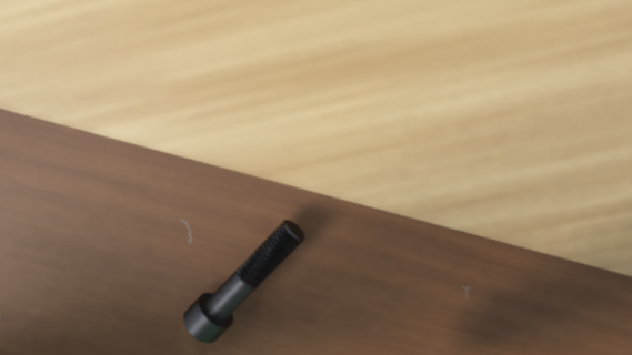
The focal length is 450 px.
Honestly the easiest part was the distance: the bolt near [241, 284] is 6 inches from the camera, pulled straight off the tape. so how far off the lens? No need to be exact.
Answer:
6 inches, as you mentioned.
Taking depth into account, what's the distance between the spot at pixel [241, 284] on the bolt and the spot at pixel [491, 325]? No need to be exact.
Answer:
I get 4 inches.
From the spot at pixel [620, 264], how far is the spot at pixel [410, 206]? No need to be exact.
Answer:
I get 3 inches.
